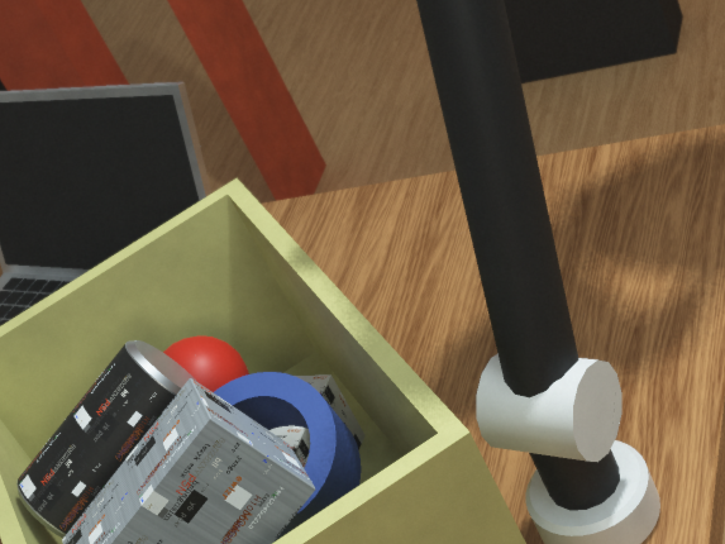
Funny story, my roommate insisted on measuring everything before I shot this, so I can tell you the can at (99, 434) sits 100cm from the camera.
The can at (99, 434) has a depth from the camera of 100cm.
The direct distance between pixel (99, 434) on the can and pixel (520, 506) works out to 30.7cm.
